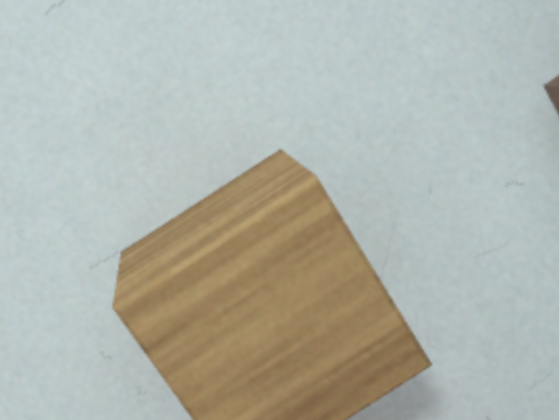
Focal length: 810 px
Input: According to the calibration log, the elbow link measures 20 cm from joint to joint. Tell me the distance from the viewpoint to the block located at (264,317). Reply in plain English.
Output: Depth: 19.1 cm.
